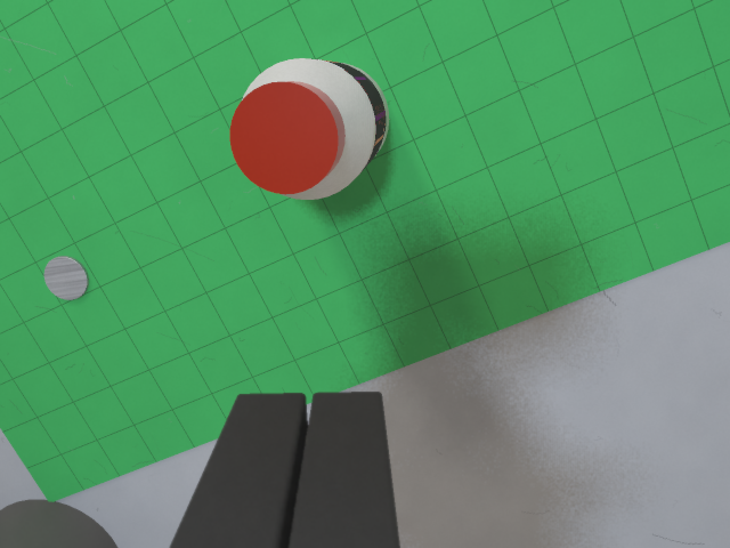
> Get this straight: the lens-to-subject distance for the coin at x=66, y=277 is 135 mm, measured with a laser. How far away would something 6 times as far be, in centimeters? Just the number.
81
